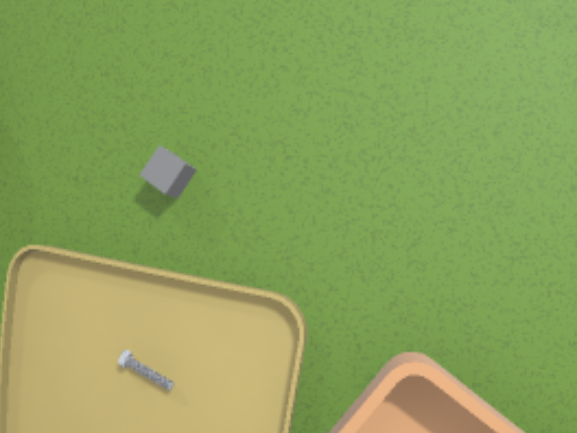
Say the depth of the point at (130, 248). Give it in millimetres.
I'd say 319 mm.
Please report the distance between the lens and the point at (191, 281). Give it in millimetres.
Looks like 298 mm.
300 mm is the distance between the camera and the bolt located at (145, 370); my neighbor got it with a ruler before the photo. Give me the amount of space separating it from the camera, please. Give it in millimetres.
Depth: 300 mm.
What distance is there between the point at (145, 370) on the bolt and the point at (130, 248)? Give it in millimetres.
Straight line: 73 mm.
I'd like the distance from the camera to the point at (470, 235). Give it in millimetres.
It's 286 mm away.
